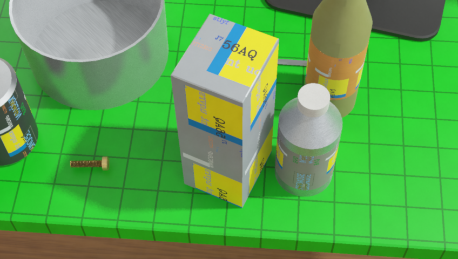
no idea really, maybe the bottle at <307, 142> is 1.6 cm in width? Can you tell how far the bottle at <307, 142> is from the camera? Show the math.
True size ≈ 6.1 cm
Edges: (277, 136), (339, 143)
Size in the image = √((339 − 277)² + (143 − 136)²) = 62 px
Focal length ≈ 790 px
Distance from the camera = focal length × true size ÷ size in the image = 790 × 6.1 ÷ 62 = 77.7 cm
